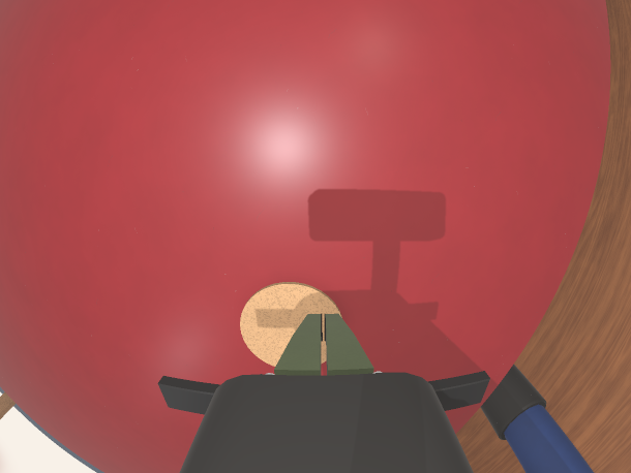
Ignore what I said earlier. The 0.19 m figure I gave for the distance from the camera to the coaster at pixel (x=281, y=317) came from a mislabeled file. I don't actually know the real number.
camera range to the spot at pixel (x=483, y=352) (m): 0.23
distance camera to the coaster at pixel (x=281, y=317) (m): 0.22
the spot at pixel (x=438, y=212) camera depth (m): 0.2
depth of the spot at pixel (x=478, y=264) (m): 0.21
